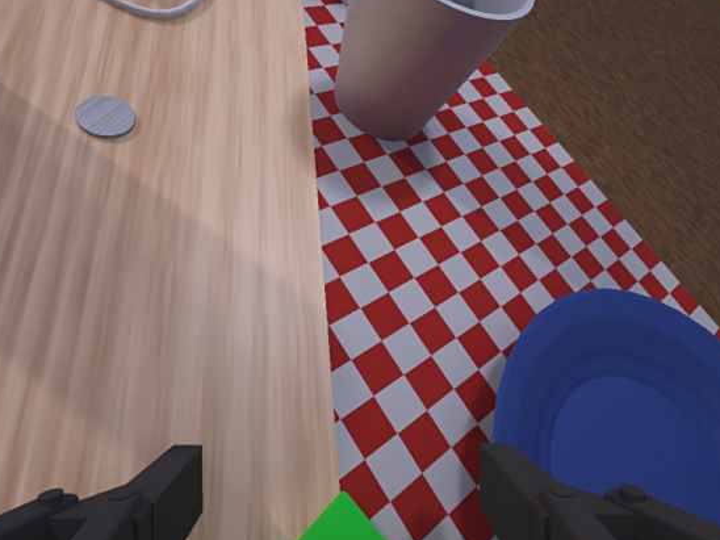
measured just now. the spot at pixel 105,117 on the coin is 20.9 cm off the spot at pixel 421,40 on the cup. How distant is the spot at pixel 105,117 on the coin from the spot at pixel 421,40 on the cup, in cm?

I get 20.9 cm.

